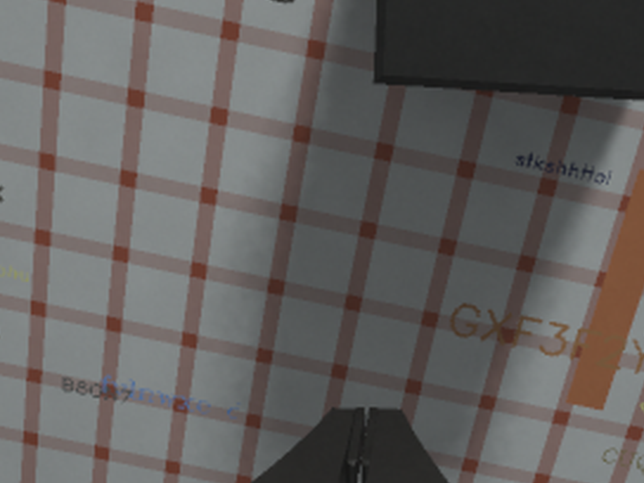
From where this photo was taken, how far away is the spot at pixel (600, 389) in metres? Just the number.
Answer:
0.142
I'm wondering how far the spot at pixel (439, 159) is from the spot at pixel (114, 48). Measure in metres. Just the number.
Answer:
0.067
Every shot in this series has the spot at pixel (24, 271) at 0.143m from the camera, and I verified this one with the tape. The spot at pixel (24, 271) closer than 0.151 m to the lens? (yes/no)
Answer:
yes
